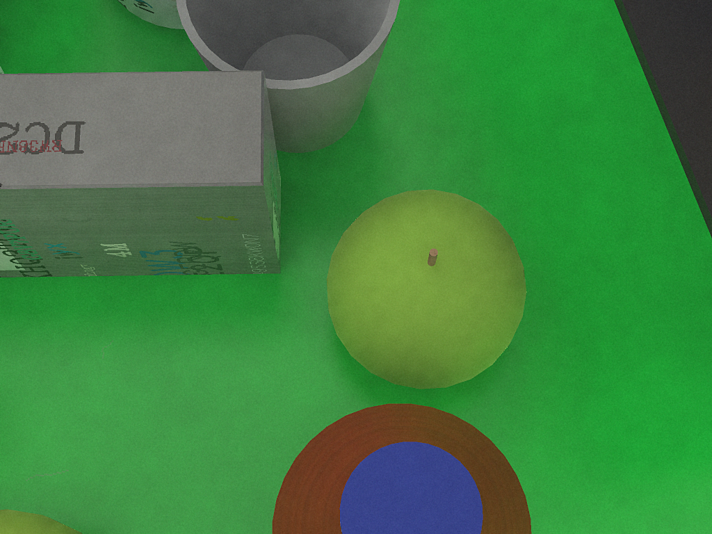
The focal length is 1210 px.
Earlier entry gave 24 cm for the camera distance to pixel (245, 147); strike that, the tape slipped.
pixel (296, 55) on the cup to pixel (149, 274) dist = 10 cm
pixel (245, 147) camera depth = 35.1 cm
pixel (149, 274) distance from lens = 43.3 cm
